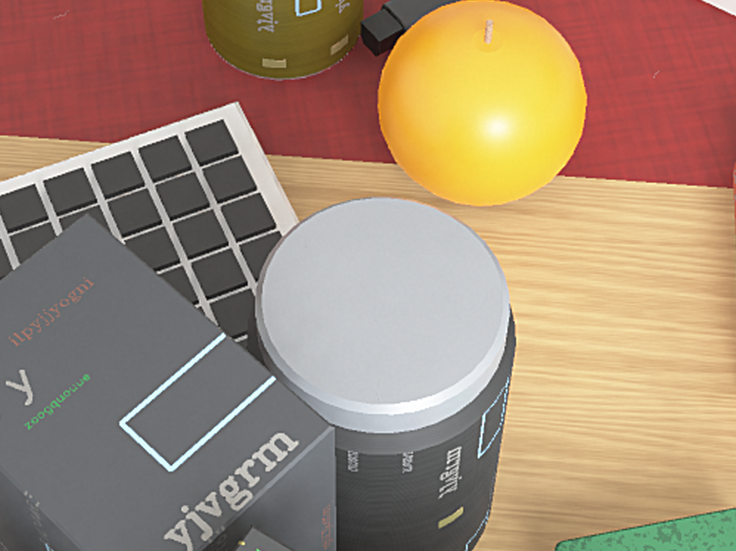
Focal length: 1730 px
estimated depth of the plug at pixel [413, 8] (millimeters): 704
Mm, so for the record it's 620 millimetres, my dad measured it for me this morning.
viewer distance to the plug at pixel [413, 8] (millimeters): 620
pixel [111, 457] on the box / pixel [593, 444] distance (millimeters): 216
